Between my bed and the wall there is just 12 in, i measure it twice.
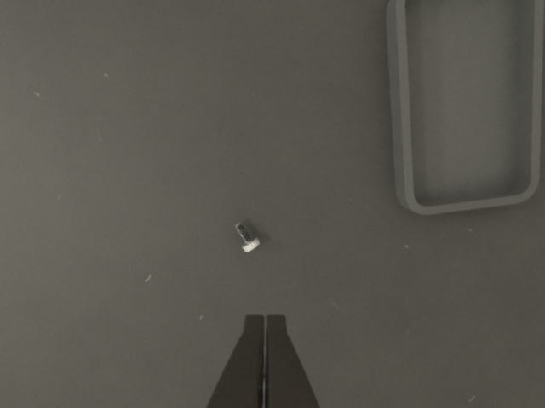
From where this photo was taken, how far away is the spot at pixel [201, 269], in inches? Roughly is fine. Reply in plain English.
Looks like 11 in.
